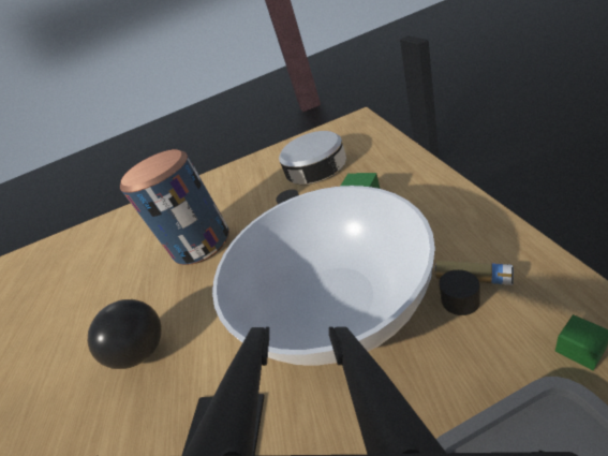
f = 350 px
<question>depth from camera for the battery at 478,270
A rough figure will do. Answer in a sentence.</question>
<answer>I'd estimate 25cm.</answer>
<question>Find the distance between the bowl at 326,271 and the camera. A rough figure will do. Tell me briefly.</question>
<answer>About 31cm.</answer>
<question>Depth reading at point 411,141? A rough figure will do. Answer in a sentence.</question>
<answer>That's 45cm.</answer>
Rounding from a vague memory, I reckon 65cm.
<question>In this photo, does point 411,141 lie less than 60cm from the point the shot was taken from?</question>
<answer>yes</answer>
